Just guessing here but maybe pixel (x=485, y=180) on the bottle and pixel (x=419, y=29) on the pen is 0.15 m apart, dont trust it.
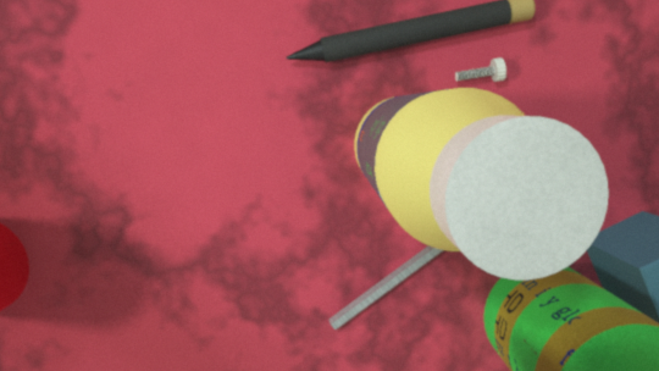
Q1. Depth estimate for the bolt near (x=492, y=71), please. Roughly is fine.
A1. 0.22 m

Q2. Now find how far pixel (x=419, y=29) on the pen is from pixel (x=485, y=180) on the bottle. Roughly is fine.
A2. 0.13 m

